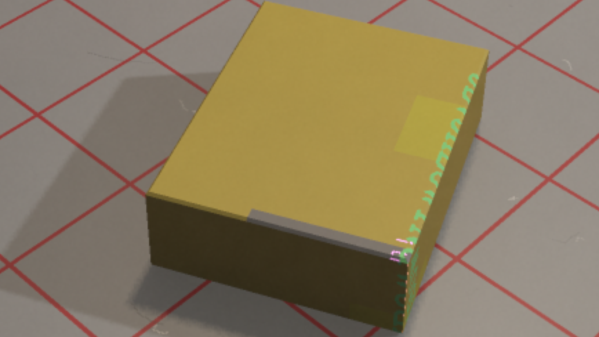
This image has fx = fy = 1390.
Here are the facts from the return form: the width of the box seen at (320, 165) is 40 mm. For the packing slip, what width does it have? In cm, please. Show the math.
True span = 4.0 cm, as given
There's nothing to calculate: the width is 4.0 cm.
